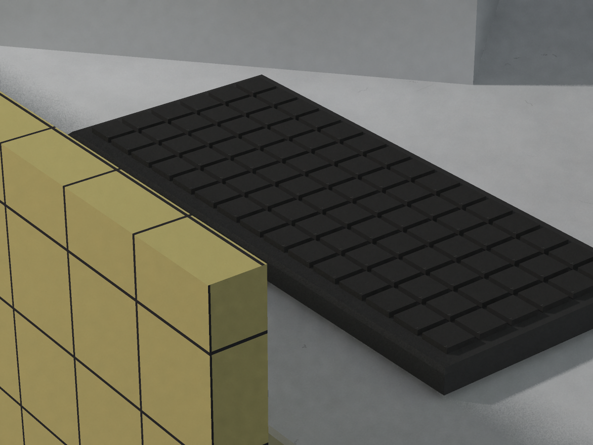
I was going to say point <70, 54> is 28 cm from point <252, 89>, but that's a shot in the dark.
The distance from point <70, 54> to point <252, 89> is 14.4 cm.
